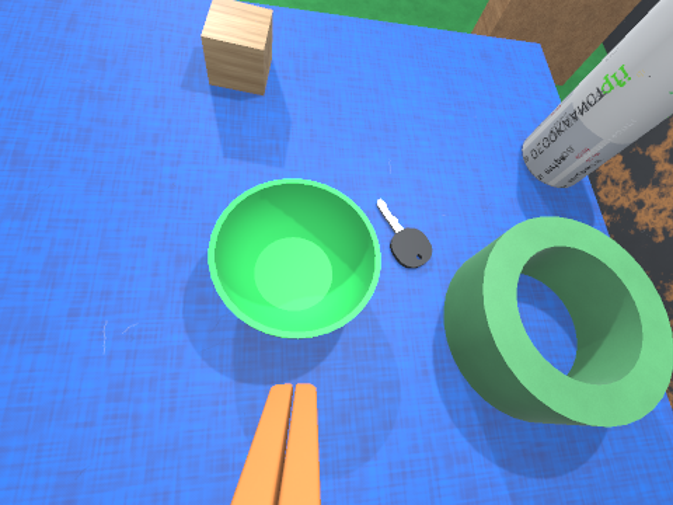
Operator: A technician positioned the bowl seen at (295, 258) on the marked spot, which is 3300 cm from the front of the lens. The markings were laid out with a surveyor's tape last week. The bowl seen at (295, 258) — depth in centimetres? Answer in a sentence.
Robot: Roughly 23 cm. The 3300 cm figure must have the wrong number or unit.
